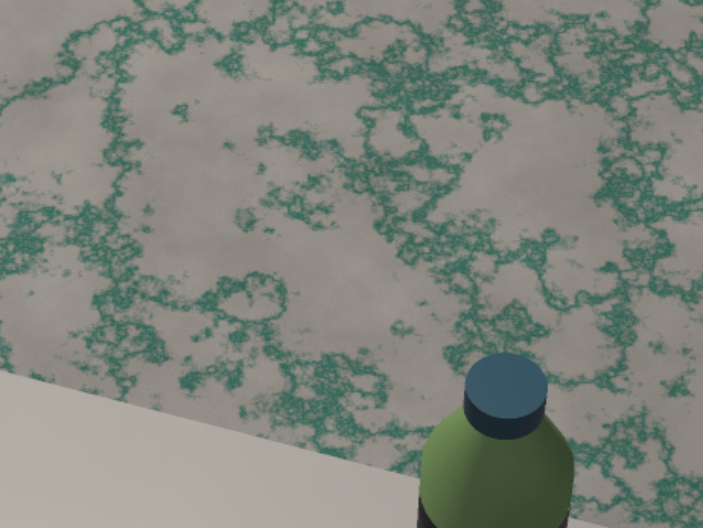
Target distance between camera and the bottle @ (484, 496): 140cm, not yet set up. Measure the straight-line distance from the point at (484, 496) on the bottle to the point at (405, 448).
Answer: roughly 17.1cm
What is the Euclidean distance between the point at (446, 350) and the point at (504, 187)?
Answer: roughly 10cm
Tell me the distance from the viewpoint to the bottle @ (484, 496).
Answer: roughly 103.4cm
